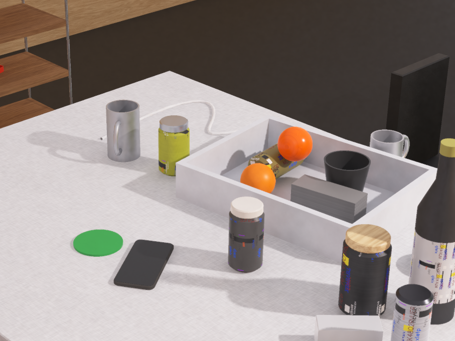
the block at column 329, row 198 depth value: 6 ft
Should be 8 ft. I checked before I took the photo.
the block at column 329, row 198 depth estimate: 8 ft
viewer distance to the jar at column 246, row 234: 7 ft
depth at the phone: 8 ft
